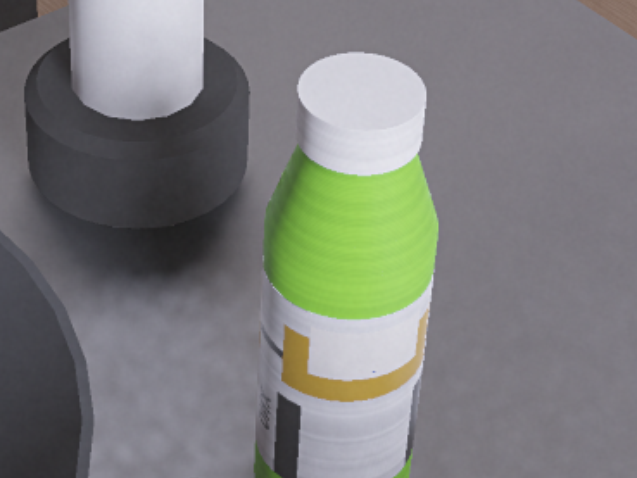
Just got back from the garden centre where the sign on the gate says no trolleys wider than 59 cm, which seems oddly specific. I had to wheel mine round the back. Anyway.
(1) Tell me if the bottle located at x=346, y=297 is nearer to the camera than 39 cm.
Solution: No.
